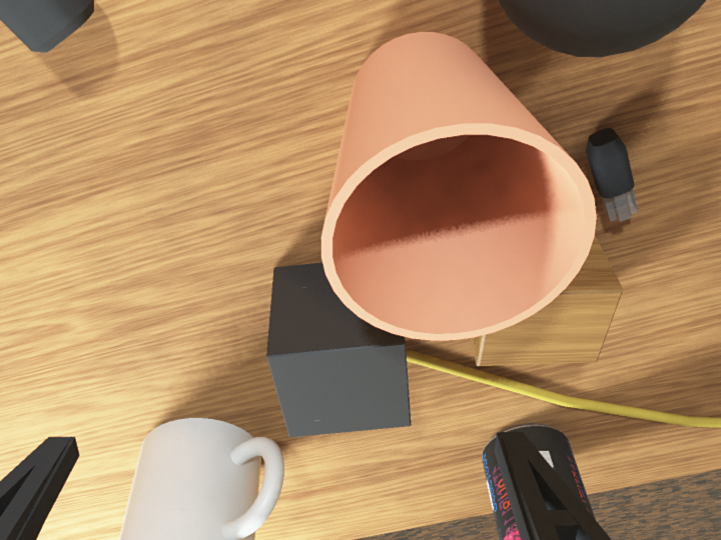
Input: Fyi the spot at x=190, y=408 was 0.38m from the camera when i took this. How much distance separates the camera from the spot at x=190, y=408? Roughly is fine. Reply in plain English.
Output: Using the given value, 0.38m.
